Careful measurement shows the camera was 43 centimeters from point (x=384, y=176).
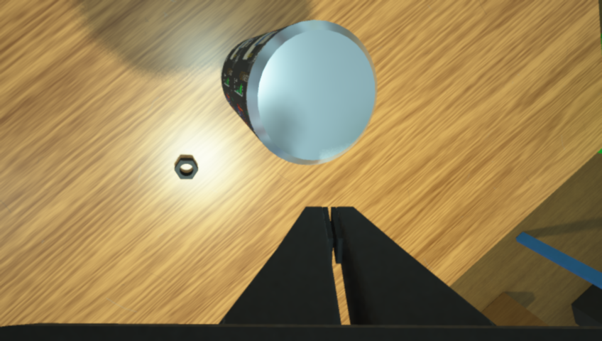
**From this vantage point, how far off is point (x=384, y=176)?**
43 centimeters

